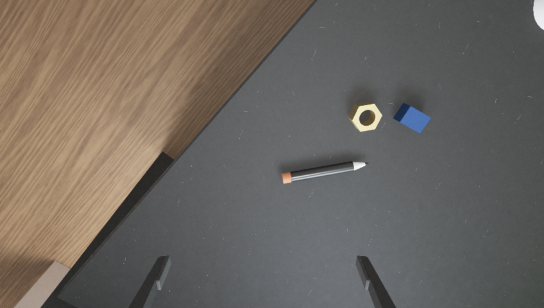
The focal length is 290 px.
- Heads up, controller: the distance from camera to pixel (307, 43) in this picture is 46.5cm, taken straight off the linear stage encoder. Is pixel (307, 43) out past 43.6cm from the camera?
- yes
